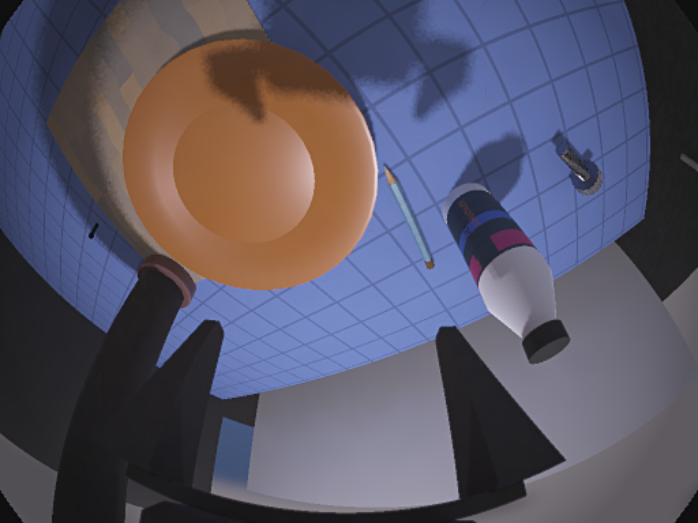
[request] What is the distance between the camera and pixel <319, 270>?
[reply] 0.262 m
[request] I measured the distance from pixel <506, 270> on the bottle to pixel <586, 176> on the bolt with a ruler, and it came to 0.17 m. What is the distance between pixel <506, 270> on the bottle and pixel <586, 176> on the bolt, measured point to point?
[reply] 0.17 m
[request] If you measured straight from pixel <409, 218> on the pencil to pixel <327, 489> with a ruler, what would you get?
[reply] 0.595 m
